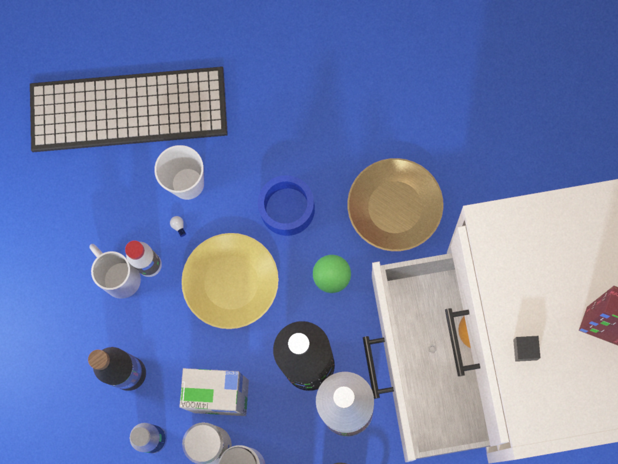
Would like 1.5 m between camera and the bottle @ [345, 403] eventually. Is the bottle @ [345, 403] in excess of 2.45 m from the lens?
no
